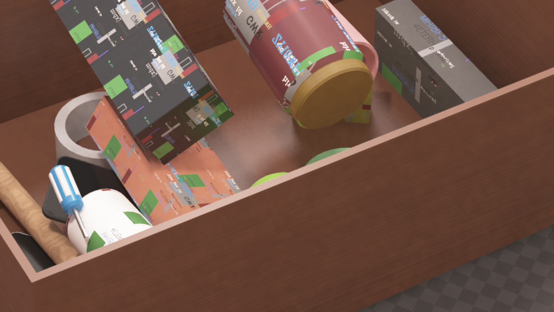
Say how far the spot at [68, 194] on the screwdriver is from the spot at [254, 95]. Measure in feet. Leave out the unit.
1.1

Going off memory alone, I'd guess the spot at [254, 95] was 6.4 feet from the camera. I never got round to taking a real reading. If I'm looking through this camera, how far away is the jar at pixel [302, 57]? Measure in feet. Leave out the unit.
5.2

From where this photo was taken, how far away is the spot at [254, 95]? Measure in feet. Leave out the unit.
6.2

